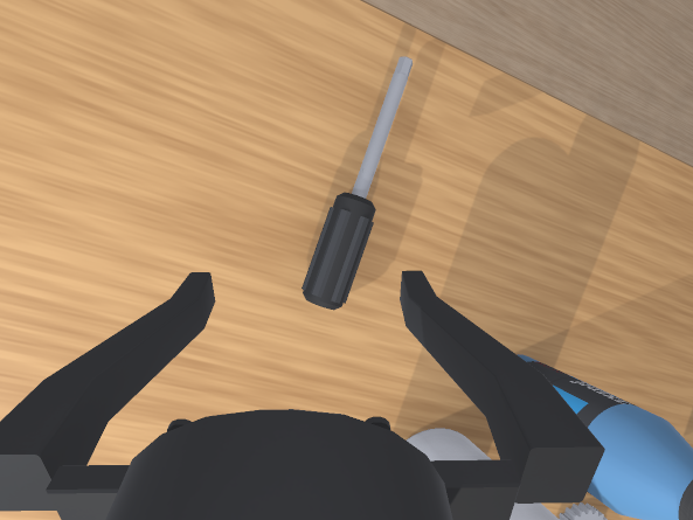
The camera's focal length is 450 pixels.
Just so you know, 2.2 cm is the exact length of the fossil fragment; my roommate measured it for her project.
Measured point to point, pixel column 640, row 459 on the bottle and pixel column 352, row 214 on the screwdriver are 17.4 cm apart.
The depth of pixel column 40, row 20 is 20.9 cm.
